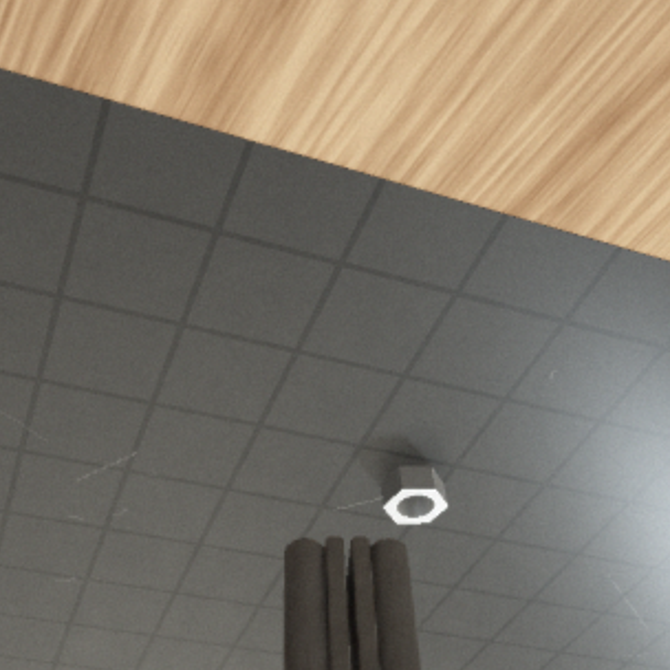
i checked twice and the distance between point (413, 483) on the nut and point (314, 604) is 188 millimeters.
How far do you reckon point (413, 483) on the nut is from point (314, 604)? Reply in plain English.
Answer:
Straight line: 188 millimeters.
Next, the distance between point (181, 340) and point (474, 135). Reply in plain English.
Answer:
106 millimeters
